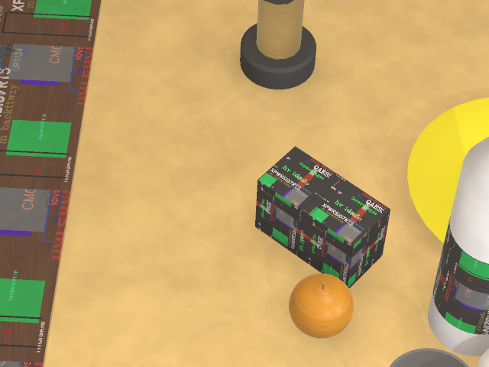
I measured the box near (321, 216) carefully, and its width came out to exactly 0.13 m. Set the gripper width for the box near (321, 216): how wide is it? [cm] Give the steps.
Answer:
Real span ~ 13.0 cm (as stated)
Answer: 13.0 cm
